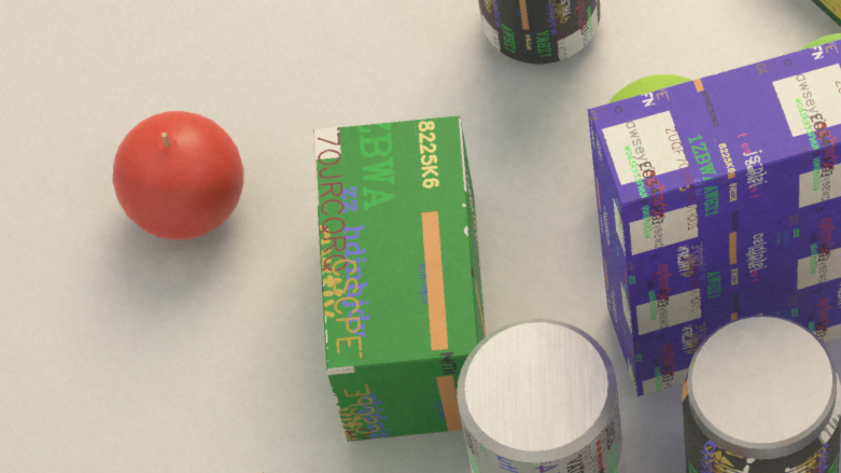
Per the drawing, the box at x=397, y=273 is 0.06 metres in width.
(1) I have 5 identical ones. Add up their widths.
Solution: 0.3 metres
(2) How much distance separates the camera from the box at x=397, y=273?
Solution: 1.15 metres
